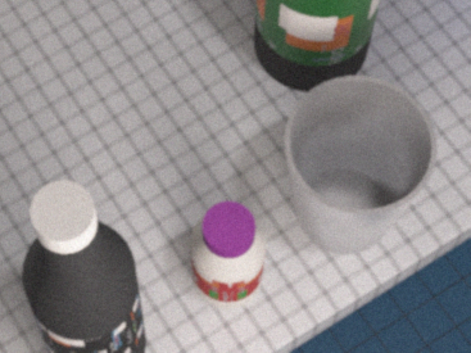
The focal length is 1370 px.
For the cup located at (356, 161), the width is 8.2 centimetres.
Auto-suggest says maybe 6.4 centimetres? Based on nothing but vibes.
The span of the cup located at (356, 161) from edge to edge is 8.2 centimetres.
